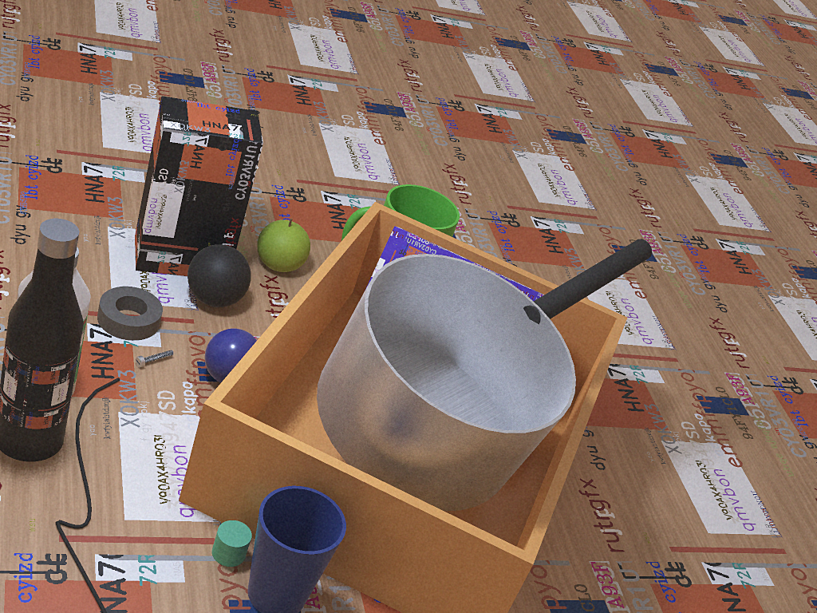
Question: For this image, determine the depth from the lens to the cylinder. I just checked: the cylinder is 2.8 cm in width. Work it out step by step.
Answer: Actual span: about 2.8 cm, as given
Edge pixels: (215, 538), (248, 548)
Apparent span = sqrt((248 - 215)^2 + (548 - 538)^2) = 34 px
Focal length: about 1220 px
Depth = focal length * actual span / apparent span = 1220 * 2.8 / 34 = 100.5 cm
